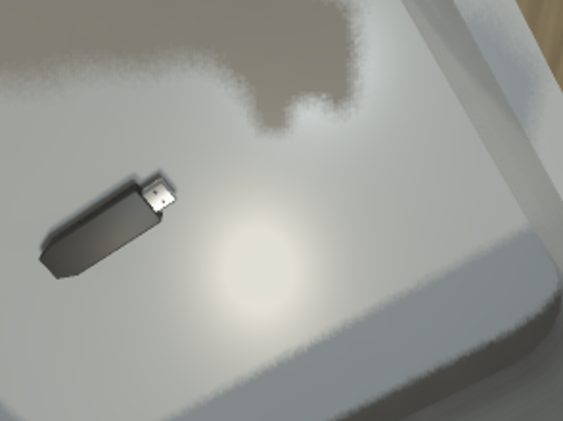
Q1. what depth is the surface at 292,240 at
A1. 8.6 inches

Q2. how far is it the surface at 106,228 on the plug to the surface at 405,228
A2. 3.4 inches

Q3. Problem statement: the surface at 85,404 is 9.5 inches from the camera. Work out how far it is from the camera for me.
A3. 9.5 inches

